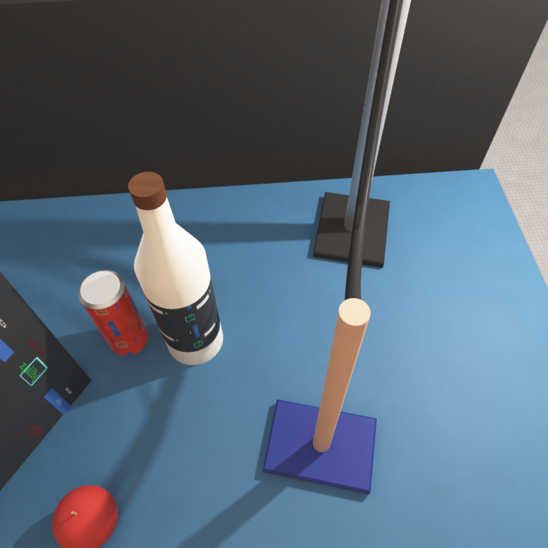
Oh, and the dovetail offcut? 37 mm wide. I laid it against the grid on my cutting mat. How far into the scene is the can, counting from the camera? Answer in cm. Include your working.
True size ≈ 5.1 cm
Edges: (96, 325), (133, 301)
Size in pixels = √((133 - 96)² + (325 - 301)²) = 44 px
Focal length ≈ 500 px
Distance from the camera = focal length × true size / size in pixels = 500 × 5.1 / 44 = 58.0 cm
